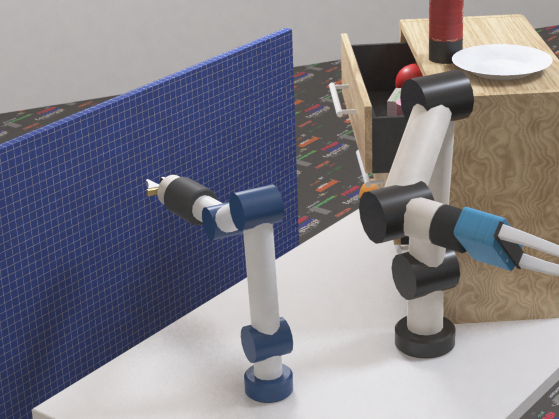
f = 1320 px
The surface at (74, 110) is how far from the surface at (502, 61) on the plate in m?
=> Looks like 3.75 meters.
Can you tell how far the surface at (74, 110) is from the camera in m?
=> It's roughly 5.82 meters from the lens.
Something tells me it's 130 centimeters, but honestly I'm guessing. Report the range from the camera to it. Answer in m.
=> 5.82 meters, roughly.
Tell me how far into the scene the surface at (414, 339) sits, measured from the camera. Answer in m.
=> 2.22 meters.
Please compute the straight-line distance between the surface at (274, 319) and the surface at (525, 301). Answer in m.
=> My estimate is 0.5 meters.
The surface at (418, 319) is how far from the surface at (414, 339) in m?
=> It's about 0.03 meters.
